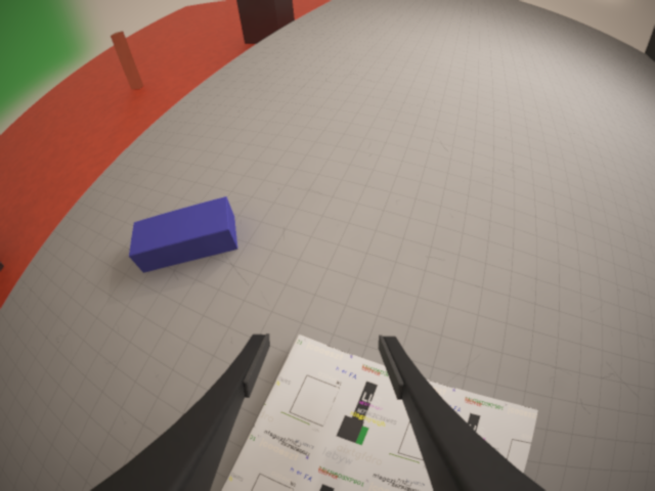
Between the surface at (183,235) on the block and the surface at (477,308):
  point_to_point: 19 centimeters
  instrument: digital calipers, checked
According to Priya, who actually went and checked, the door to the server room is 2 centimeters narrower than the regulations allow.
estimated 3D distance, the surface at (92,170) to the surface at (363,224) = 193.3 centimeters
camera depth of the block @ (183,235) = 19.8 centimeters
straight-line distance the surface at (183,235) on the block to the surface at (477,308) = 19 centimeters
